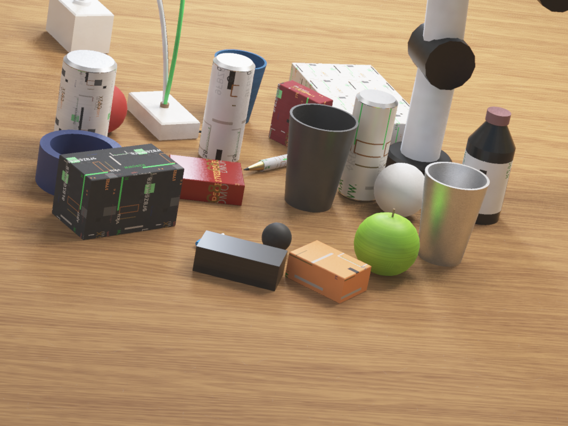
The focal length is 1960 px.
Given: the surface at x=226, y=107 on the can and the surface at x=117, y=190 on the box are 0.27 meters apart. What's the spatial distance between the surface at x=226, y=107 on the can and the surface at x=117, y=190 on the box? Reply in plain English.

The segment joining the surface at x=226, y=107 on the can and the surface at x=117, y=190 on the box has a length of 0.27 meters.

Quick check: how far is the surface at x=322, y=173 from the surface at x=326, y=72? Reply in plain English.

Measured point to point, the surface at x=322, y=173 and the surface at x=326, y=72 are 0.36 meters apart.

